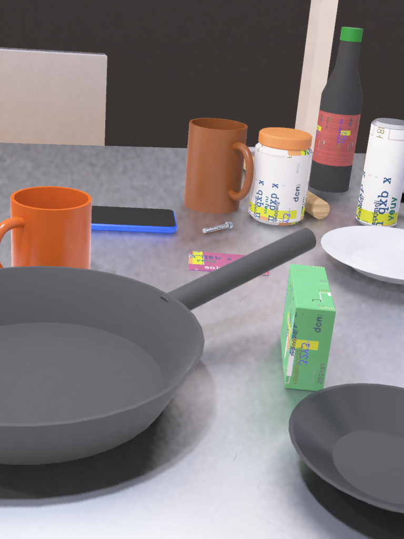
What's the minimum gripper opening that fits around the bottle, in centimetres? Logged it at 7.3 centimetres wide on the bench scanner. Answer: 7.3 centimetres
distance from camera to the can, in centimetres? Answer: 115.7 centimetres
